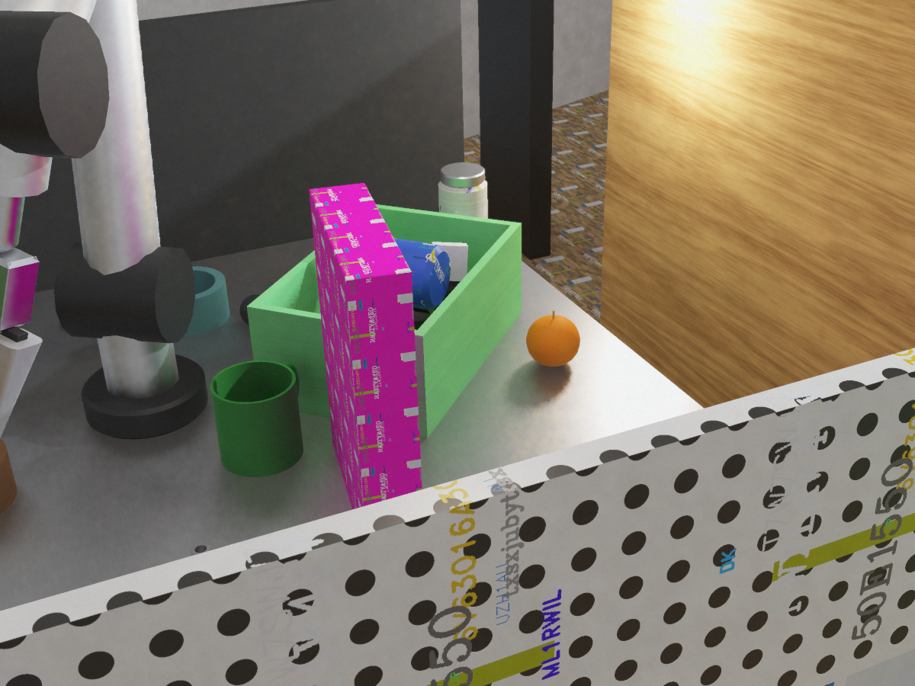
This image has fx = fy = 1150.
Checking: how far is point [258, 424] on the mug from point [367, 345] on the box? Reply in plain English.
They're about 24.2 cm apart.
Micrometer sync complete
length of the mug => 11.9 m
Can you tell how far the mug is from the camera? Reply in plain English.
Approximately 110.7 cm.
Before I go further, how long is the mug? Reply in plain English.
I think there's been a mix-up: it looks like 11.9 cm, not 11.9 m.
